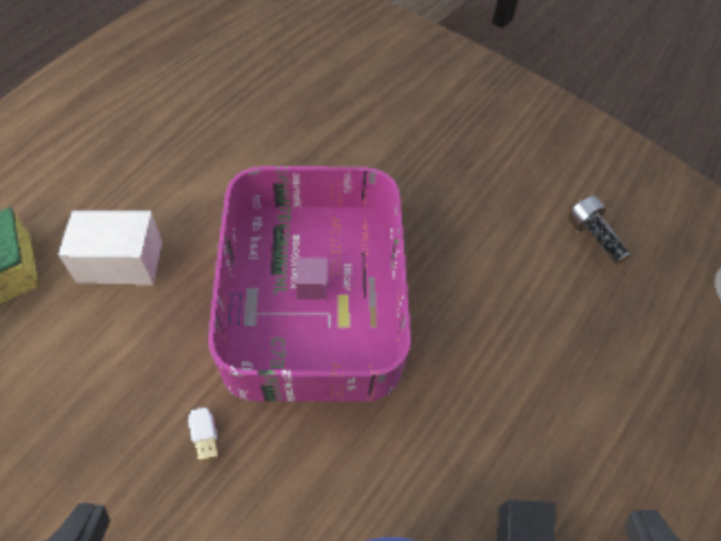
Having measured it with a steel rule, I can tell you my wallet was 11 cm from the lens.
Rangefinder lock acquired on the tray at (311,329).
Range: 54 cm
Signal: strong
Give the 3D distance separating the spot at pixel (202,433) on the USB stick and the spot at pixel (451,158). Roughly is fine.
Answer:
41 cm
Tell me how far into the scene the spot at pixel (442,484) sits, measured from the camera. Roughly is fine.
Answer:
47 cm
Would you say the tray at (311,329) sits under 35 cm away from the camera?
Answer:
no
